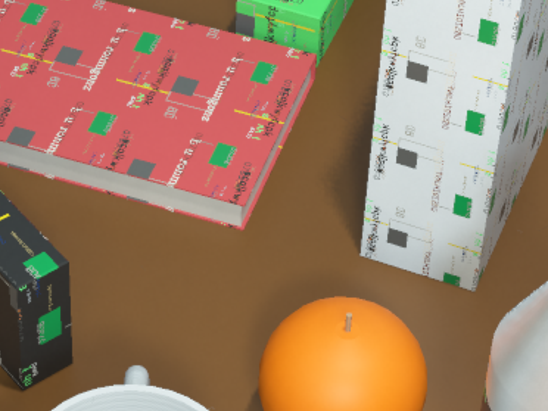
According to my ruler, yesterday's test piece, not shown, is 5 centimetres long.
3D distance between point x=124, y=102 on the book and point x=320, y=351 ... 22.8 centimetres
